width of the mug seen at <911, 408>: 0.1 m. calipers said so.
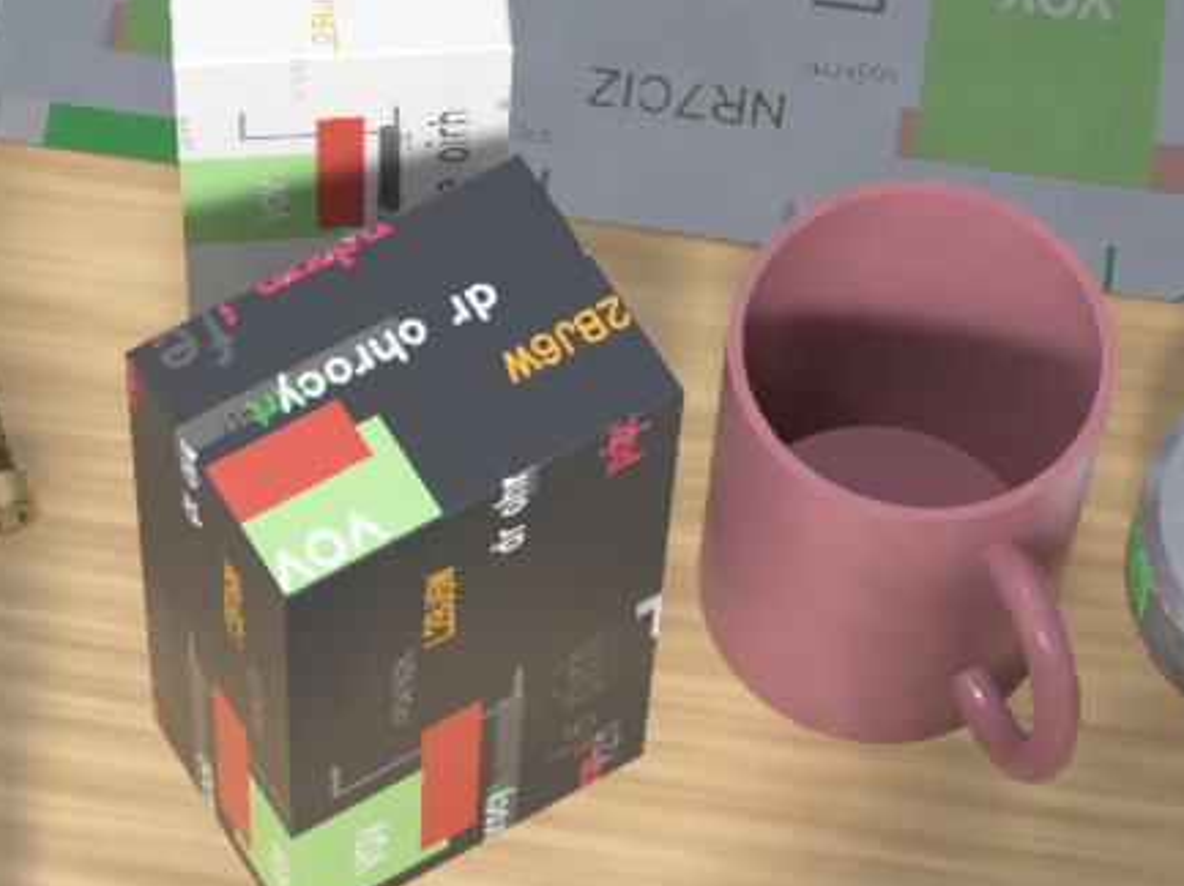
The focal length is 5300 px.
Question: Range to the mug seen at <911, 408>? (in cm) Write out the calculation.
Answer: True size ≈ 10.0 cm (as stated)
Edge pixels: (712, 454), (1084, 493)
Size in the image = √((1084 - 712)² + (493 - 454)²) = 374 px
Distance from the camera = focal length · true size / size in the image = 5300 · 10.0 / 374 = 141.7 cm
